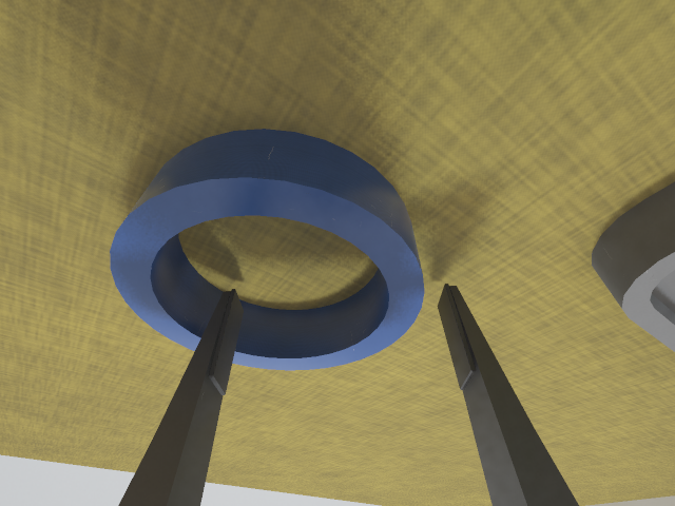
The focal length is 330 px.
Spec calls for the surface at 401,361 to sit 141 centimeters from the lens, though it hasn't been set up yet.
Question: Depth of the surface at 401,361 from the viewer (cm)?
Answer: 18.9

